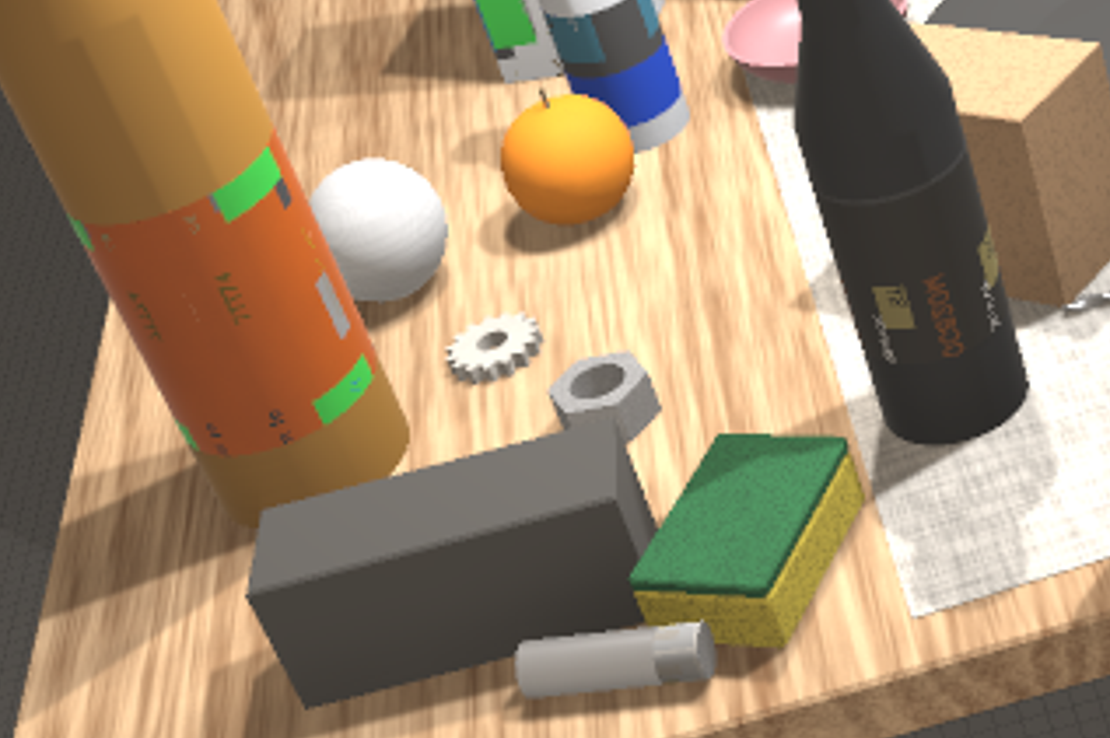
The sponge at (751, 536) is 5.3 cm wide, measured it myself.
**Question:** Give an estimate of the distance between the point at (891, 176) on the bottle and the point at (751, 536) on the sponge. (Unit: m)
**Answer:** Straight line: 0.119 m.

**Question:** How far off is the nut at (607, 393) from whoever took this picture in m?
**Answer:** That's 0.883 m.

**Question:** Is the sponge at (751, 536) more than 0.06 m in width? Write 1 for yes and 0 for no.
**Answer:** 0

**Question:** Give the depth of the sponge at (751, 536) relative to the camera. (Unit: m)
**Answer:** 0.756 m.

